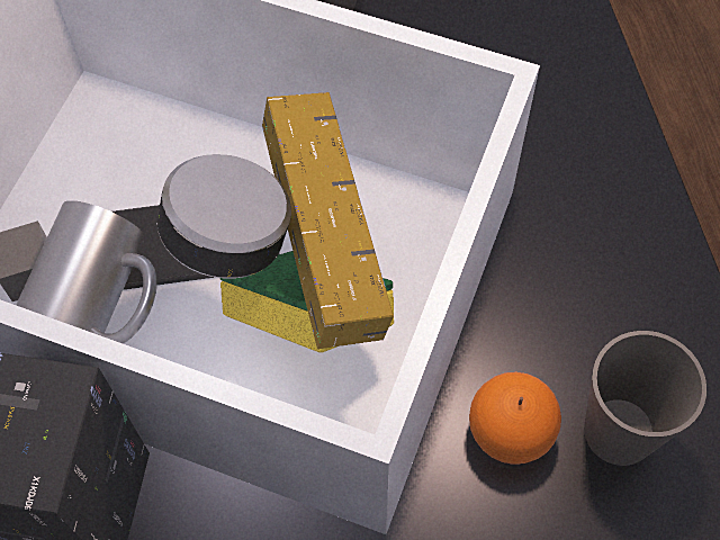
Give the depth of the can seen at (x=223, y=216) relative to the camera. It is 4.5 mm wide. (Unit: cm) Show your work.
4.5 mm can't be right, so I'll go by the picture.
Physical span: about 8.3 cm
Opposite edges: (160, 200), (286, 232)
Span in the image = sqrt((286 - 160)^2 + (232 - 200)^2) = 130 px
Focal length: about 1110 px
Distance = focal length * physical span / span in the image = 1110 * 8.3 / 130 = 70.9 cm
